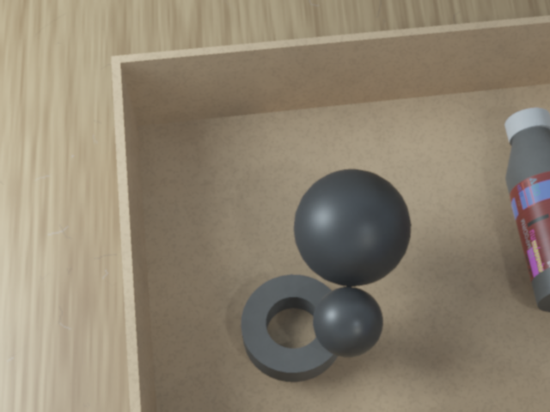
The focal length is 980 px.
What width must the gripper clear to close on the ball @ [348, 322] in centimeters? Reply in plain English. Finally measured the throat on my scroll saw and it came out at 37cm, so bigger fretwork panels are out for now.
I'd estimate 3.9 centimeters.

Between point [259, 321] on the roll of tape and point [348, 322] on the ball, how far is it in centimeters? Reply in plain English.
approx 6.5 centimeters

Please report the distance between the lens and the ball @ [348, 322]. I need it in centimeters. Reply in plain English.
The depth is 53.2 centimeters.

